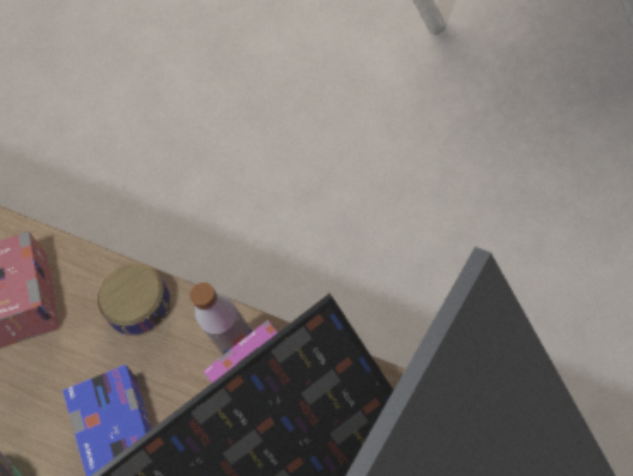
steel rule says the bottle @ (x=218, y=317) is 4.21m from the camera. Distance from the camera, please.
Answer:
That's given as 4.21m.
